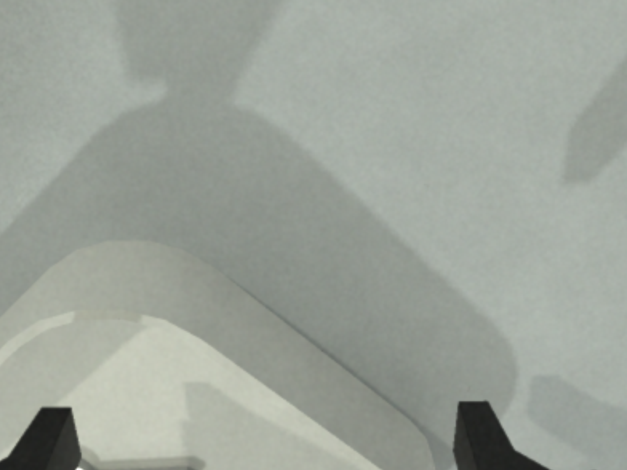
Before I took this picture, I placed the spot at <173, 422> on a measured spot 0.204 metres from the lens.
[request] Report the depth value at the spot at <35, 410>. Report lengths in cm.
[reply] 20 centimetres
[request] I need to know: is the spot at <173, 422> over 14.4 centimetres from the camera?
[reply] yep
